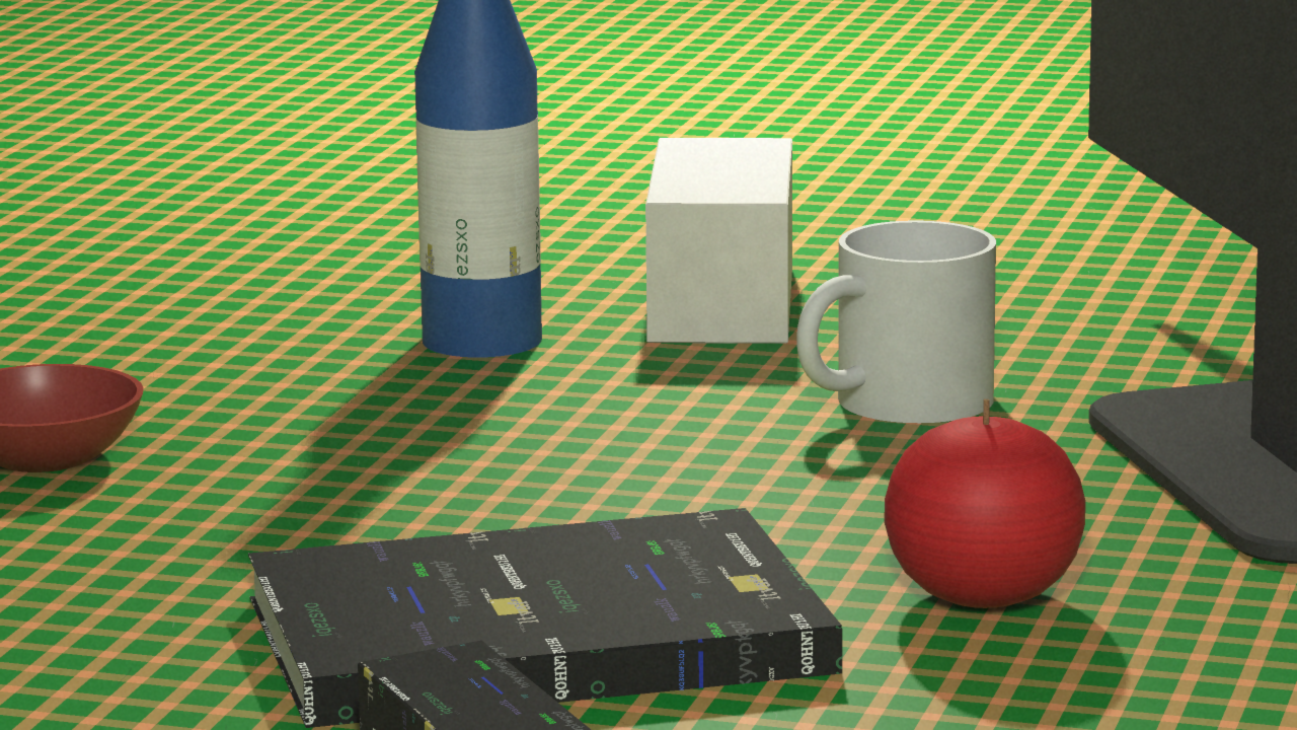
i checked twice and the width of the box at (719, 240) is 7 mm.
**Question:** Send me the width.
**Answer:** 7 mm can't be right. It looks like about 7 cm.

